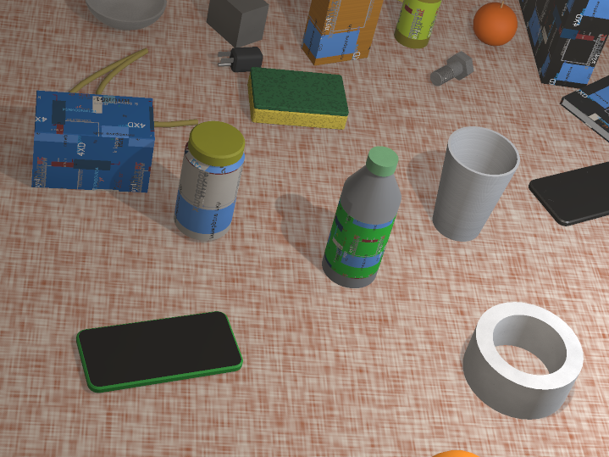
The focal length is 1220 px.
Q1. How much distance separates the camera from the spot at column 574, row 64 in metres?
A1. about 1.58 m

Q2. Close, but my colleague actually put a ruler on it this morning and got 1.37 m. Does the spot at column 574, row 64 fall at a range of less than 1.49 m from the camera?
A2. yes

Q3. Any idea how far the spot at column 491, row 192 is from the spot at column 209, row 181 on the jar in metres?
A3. about 0.26 m

